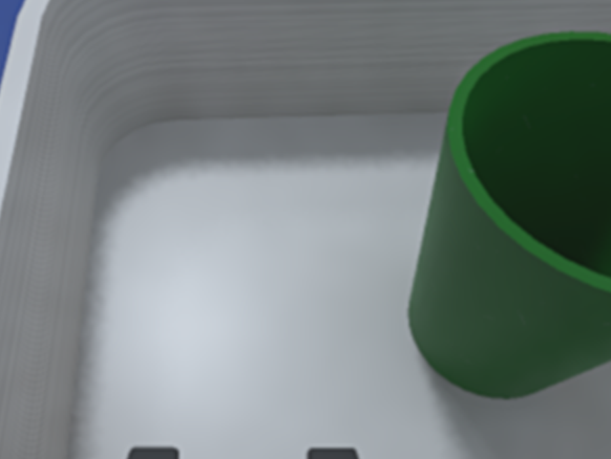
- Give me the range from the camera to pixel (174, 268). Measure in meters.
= 0.201
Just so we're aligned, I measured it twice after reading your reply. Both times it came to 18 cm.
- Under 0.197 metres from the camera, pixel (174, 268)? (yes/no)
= yes
